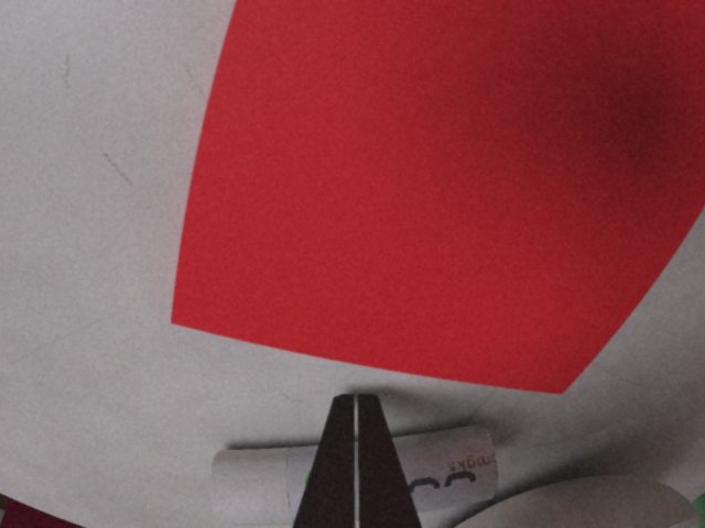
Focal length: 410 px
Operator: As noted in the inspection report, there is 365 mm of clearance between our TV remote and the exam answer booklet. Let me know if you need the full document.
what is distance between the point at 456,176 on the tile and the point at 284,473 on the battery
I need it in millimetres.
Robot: ~76 mm
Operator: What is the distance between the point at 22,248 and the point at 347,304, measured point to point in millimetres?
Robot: ~64 mm
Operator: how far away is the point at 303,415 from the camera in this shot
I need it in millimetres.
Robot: ~95 mm
